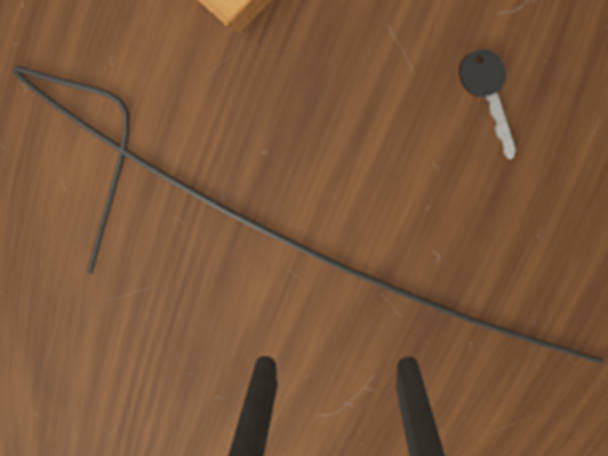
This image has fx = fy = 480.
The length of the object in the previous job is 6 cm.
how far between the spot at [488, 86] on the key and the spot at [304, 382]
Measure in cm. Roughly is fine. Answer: 17
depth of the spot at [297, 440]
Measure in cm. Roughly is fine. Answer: 26
